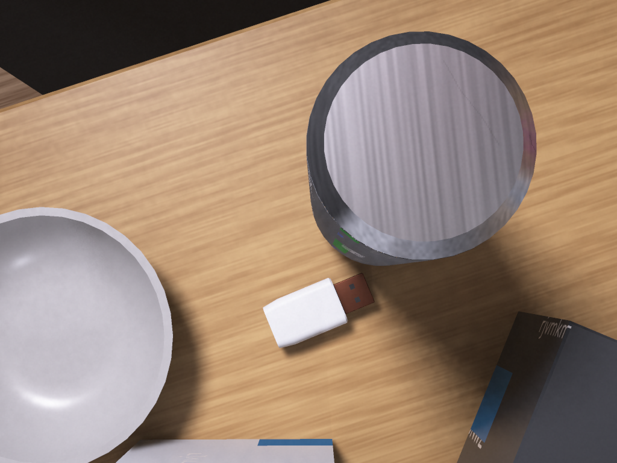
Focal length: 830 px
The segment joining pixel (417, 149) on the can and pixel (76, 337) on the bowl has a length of 181 mm.
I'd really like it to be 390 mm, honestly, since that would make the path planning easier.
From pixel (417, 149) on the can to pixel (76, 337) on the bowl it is 181 mm.
